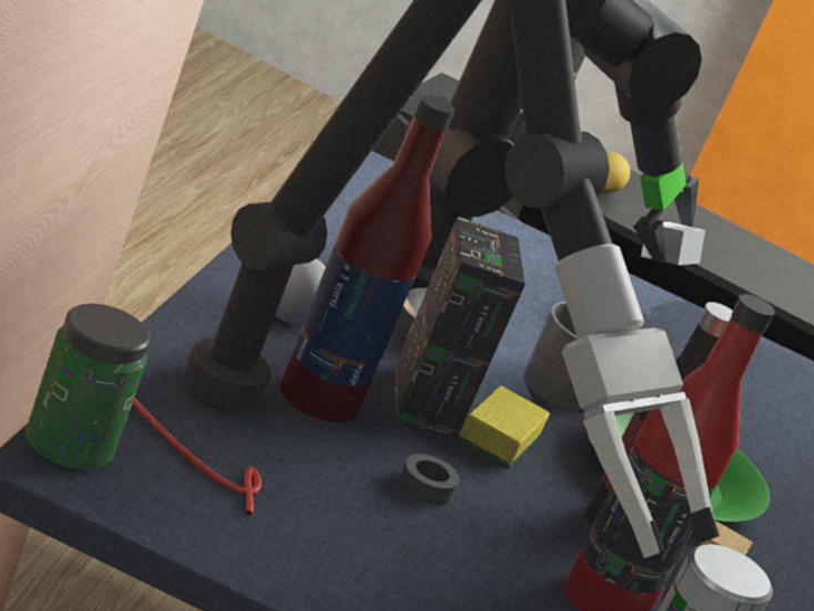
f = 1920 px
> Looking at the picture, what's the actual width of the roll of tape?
About 0.05 m.
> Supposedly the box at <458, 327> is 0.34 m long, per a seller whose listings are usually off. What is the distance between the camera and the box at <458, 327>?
About 1.72 m.
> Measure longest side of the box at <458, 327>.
About 0.19 m.
